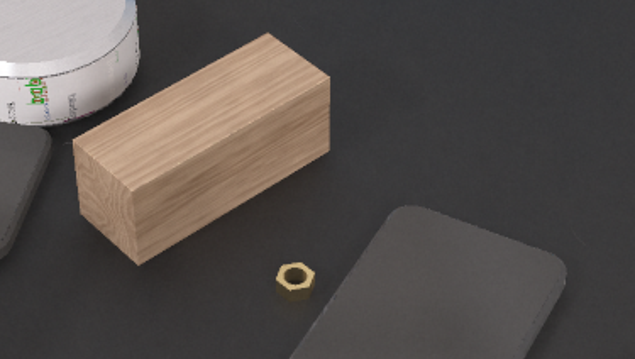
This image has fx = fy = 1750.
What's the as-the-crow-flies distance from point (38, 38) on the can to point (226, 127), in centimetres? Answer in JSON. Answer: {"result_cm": 9.9}
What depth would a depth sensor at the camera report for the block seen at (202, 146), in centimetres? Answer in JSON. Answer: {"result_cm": 65.2}
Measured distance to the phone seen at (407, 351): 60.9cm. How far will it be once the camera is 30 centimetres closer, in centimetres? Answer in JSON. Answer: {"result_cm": 30.9}
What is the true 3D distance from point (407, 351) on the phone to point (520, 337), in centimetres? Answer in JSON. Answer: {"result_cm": 4}
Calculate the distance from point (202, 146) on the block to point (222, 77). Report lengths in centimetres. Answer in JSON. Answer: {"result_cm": 4}
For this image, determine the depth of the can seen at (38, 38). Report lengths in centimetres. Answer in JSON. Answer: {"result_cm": 69.1}
